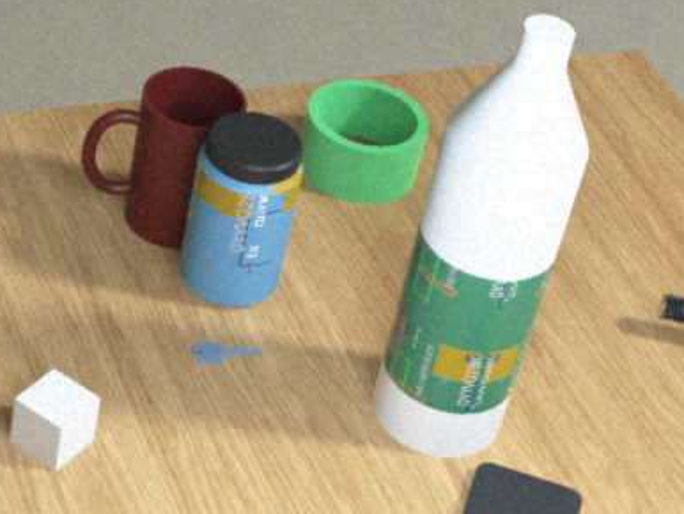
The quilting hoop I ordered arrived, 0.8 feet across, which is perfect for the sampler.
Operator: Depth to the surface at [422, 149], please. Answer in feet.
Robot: 5.5 feet
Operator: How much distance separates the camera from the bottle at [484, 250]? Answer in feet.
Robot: 4.3 feet
